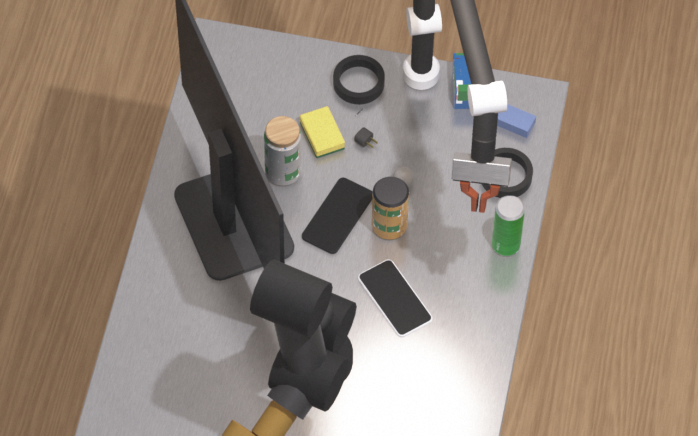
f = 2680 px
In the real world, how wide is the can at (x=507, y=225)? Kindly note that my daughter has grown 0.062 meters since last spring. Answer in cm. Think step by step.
Depth ≈ 484.1 cm
Opposite edges: (494, 224), (522, 227)
Span in the image = sqrt((522 - 494)^2 + (227 - 224)^2) = 28 px
True span = depth * span in the image / focal length = 484.1 * 28 / 2680 = 5.1 cm
